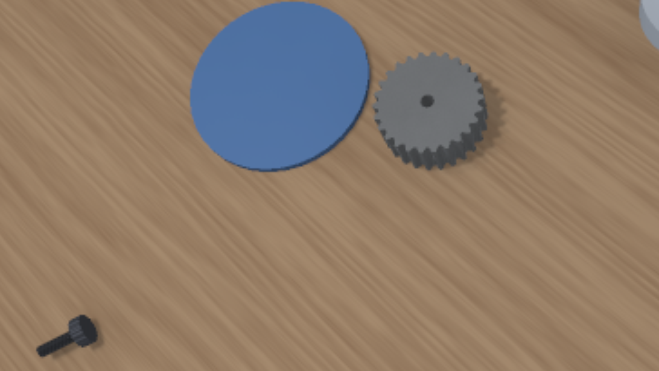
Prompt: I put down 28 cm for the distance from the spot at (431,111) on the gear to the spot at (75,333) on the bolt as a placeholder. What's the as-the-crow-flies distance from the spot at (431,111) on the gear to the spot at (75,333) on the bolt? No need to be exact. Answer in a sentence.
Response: The spot at (431,111) on the gear and the spot at (75,333) on the bolt are 19 cm apart.

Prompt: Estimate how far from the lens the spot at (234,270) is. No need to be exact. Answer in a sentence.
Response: Relative to the camera, the spot at (234,270) sits at a depth of 38 cm.

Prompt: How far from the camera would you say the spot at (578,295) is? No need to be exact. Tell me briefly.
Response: The depth of the spot at (578,295) is 33 cm.

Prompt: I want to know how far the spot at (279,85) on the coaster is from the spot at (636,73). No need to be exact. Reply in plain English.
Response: Straight-line distance, the spot at (279,85) on the coaster to the spot at (636,73): 17 cm.

